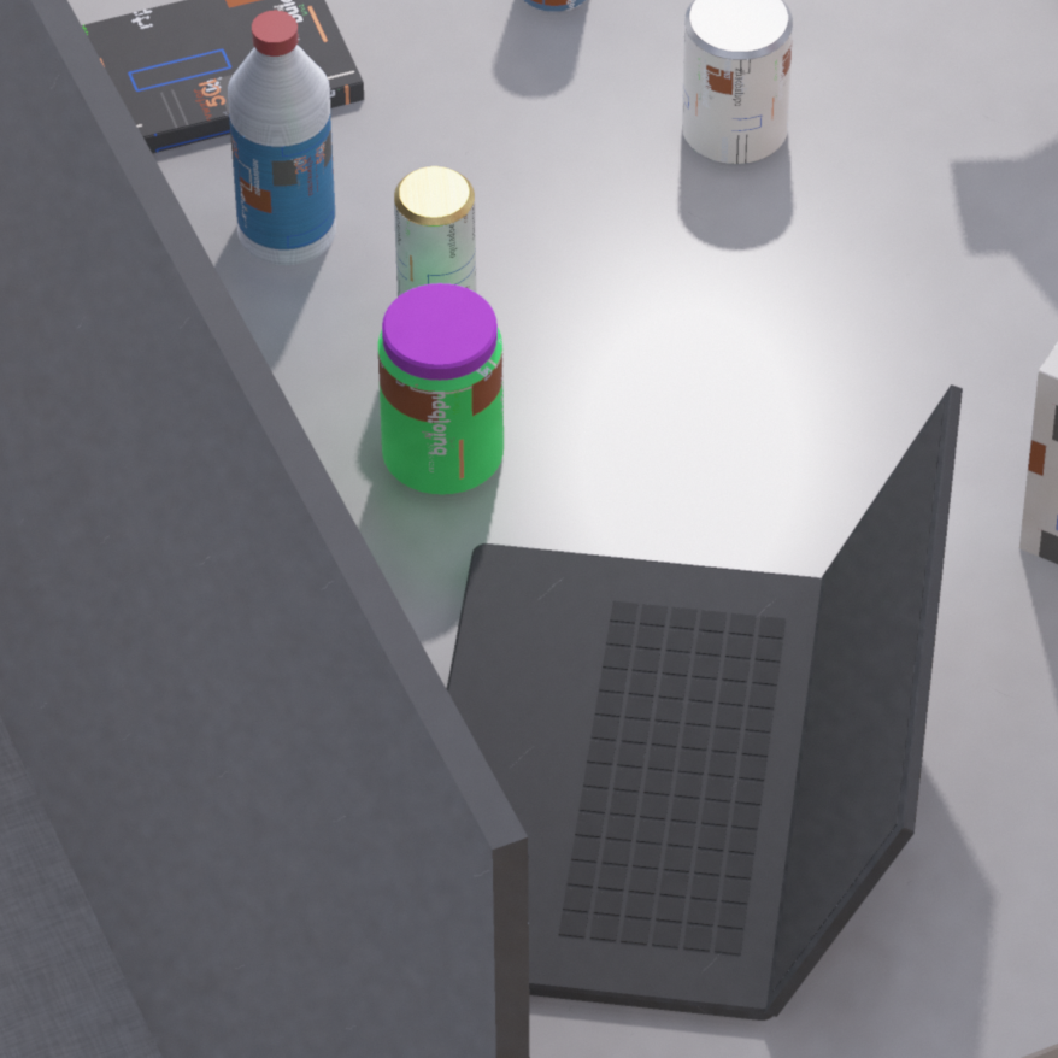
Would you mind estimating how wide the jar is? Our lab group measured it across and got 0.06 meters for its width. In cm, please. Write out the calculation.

True size ~ 6.0 cm, as given
No estimate is needed, so the answer is 6.0 cm.
